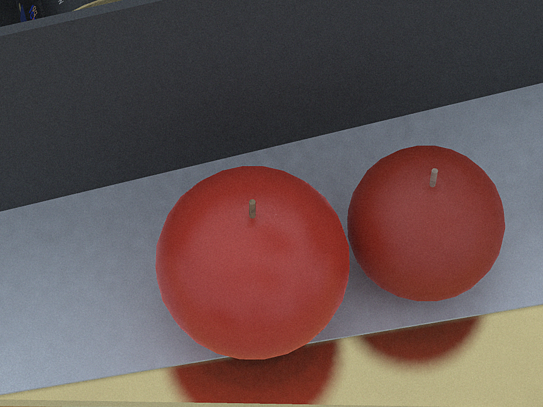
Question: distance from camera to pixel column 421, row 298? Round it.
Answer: about 65 cm

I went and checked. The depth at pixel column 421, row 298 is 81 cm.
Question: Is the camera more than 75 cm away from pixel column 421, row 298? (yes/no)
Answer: yes

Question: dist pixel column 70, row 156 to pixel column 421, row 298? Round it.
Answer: about 20 cm

